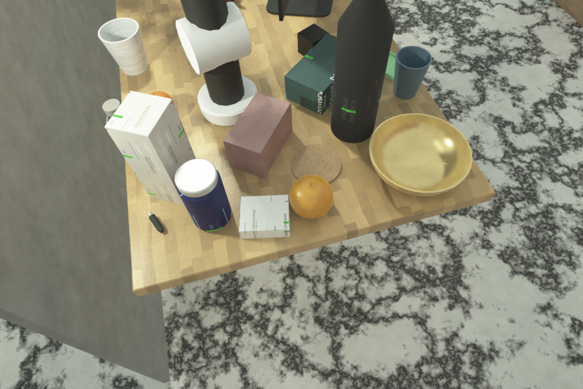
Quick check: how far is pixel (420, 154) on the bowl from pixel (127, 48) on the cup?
I get 65.3 cm.
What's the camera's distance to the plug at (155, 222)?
Maybe 69 cm.
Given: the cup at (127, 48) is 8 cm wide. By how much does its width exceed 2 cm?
That comes to 6 cm.
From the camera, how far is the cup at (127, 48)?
Depth: 87.9 cm.
